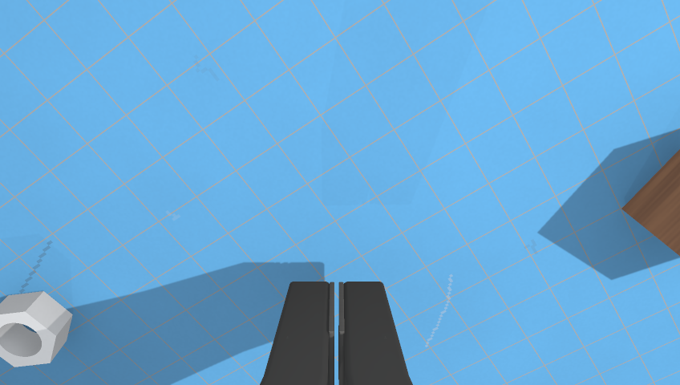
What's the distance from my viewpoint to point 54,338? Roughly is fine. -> Looks like 12 cm.
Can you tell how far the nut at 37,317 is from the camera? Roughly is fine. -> It's 12 cm away.
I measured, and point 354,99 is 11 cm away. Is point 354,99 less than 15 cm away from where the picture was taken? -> yep
